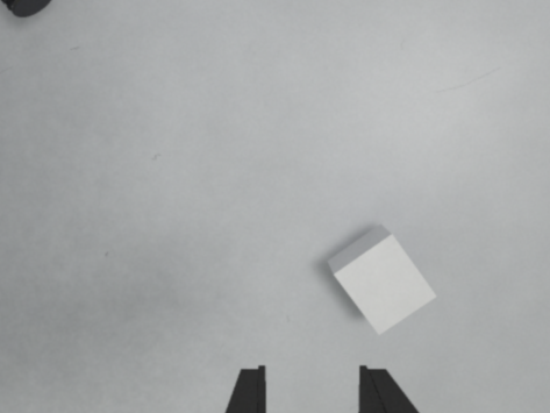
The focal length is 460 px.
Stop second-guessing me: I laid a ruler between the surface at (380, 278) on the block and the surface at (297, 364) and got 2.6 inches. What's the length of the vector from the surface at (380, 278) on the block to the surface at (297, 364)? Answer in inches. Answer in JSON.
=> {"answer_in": 2.6}
